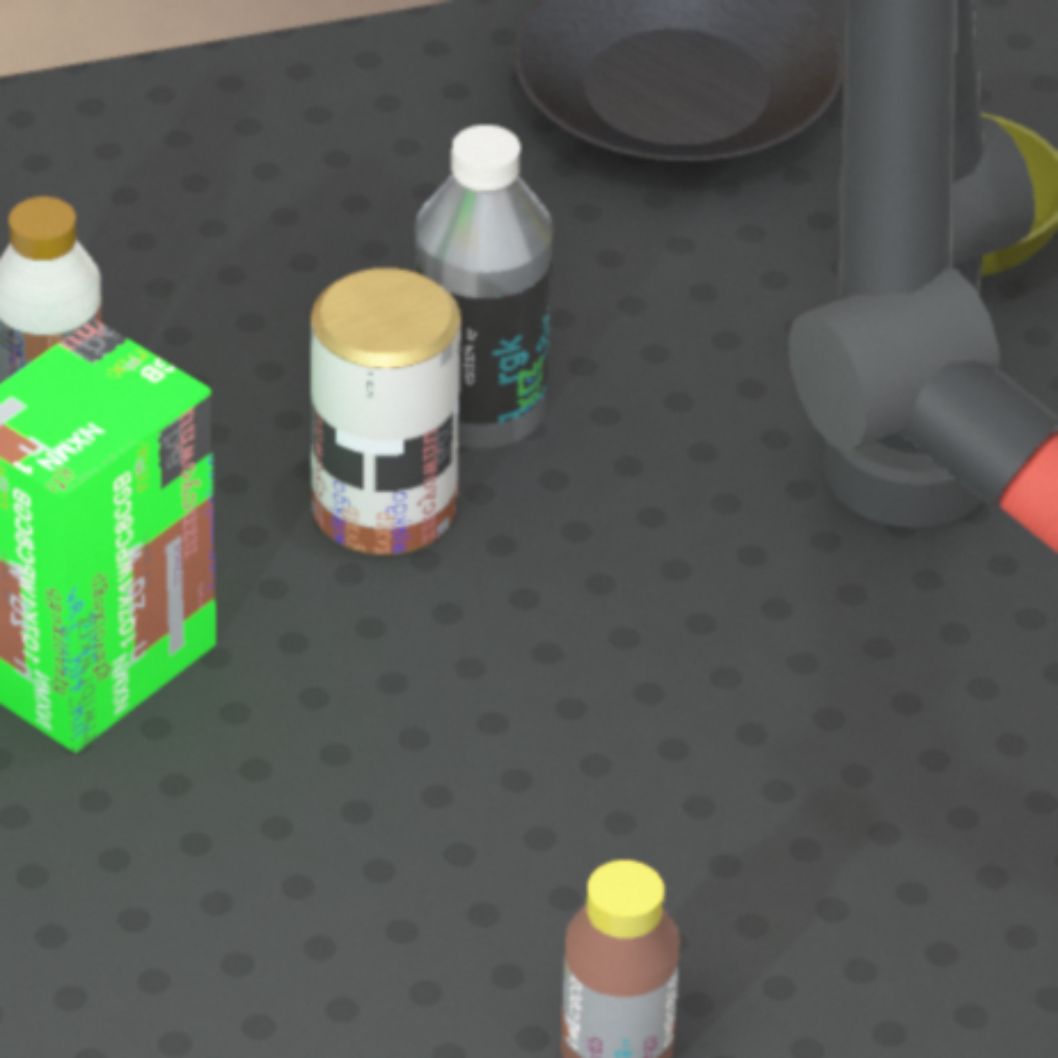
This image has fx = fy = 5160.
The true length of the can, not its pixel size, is 0.13 m.
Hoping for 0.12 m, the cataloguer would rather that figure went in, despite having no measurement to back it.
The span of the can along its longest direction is 0.13 m.
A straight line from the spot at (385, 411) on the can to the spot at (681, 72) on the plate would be 0.39 m long.
